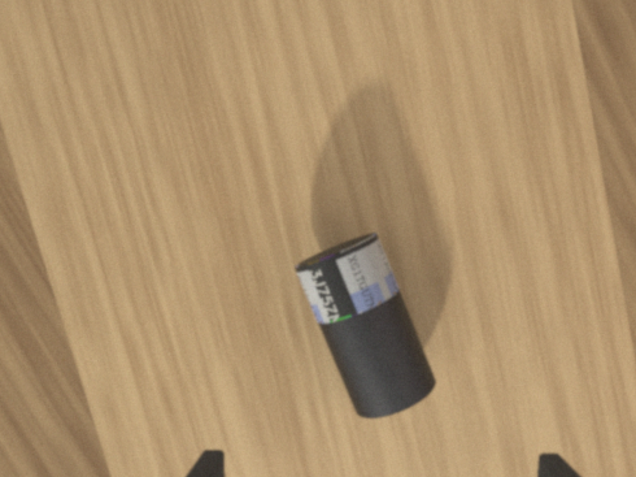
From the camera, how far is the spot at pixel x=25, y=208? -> It's 0.226 metres away.
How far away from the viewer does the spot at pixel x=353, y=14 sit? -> 0.211 metres.
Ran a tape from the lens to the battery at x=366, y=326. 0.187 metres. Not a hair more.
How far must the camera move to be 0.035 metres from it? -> That would be 0.152 metres.
